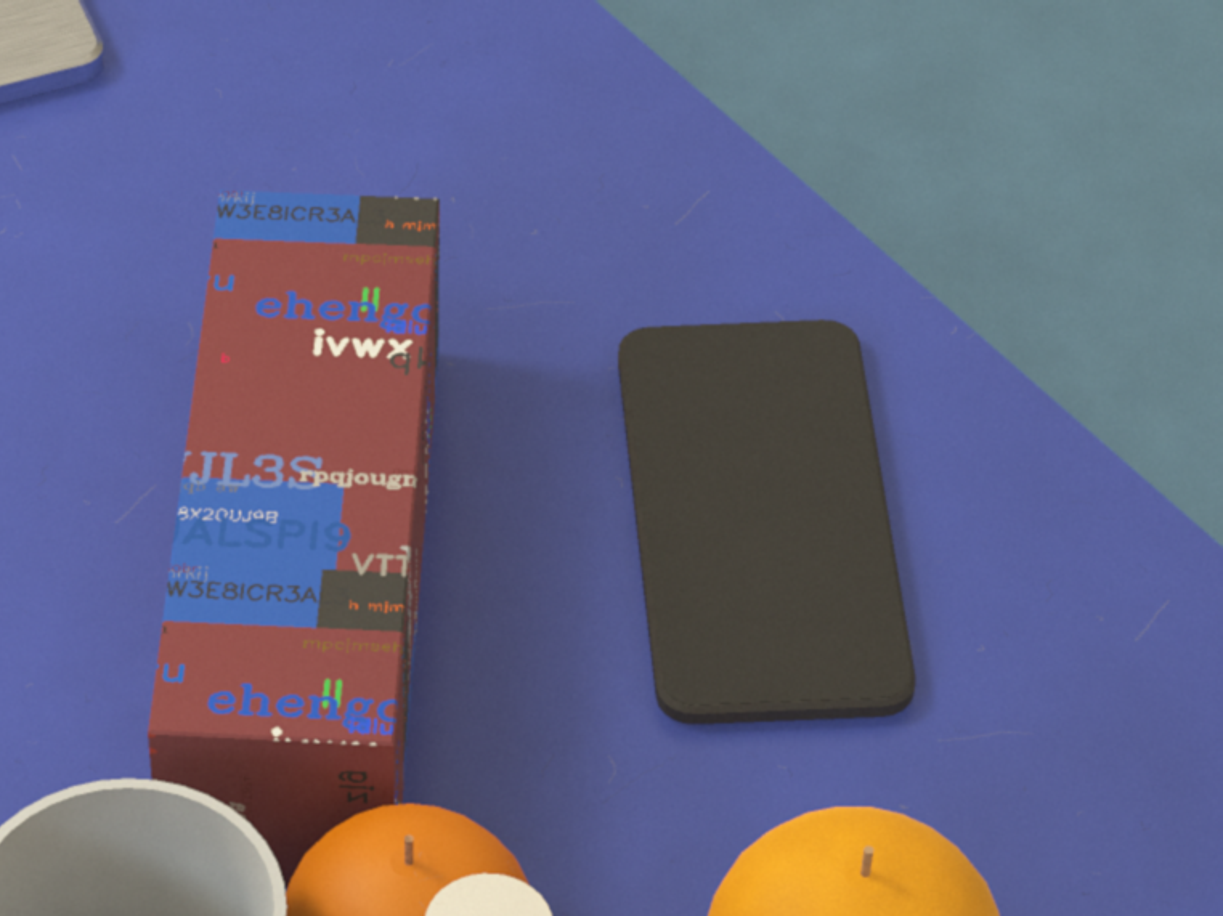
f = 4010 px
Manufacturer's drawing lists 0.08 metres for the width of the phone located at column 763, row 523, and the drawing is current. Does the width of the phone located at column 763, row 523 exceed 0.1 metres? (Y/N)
N

